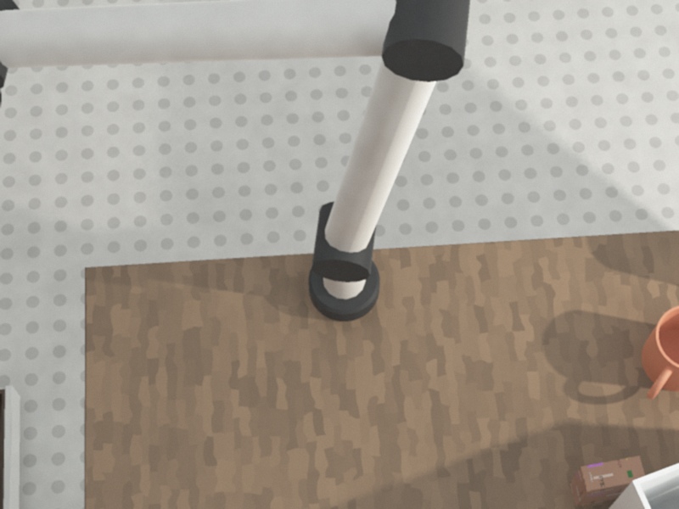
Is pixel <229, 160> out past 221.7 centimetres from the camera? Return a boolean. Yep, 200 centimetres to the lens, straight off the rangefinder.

False

